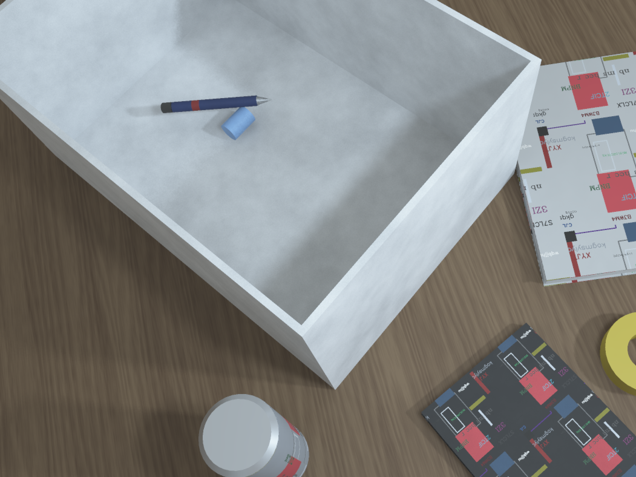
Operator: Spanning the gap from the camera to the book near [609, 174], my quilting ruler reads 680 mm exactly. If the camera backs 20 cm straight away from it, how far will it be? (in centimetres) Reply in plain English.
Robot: Going by the figure you gave, it's 88 cm.
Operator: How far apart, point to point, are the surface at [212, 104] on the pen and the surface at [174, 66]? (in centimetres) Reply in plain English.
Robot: It comes to 10.4 cm.
